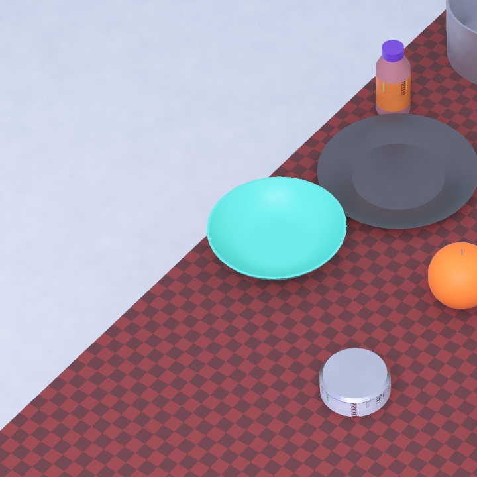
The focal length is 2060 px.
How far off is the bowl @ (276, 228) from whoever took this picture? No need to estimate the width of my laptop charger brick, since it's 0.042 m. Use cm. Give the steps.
True span ≈ 17.7 cm
Edges: (207, 228), (346, 228)
Apparent span = 346 - 207 = 139 px
Distance = focal length × true span / apparent span = 2060 × 17.7 / 139 = 262.3 cm
